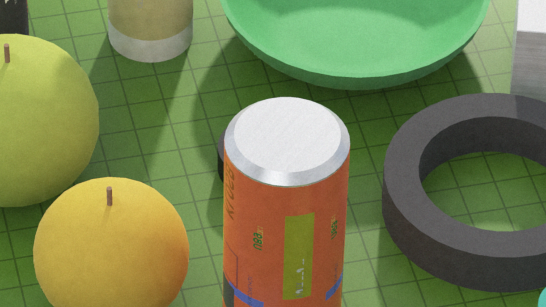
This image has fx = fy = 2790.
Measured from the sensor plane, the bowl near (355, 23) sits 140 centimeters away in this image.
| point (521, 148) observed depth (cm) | 134 |
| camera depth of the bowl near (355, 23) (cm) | 140 |
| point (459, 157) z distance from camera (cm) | 134 |
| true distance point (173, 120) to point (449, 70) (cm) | 14 |
